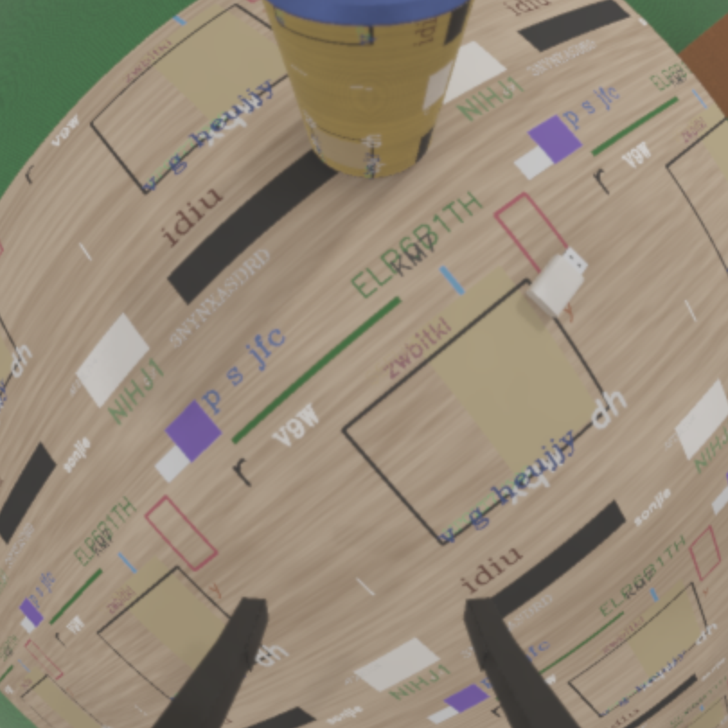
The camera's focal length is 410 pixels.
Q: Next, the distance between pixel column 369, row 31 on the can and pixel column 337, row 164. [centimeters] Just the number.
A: 10.3
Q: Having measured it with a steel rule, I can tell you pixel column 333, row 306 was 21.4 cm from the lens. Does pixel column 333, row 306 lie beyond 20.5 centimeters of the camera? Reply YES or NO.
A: YES
